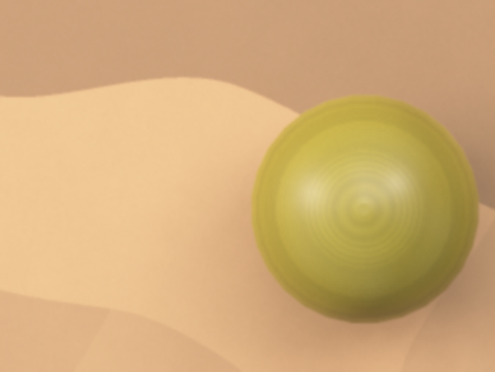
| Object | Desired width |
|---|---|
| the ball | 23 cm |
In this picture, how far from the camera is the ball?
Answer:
Around 46.8 cm
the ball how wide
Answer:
Around 3.5 cm
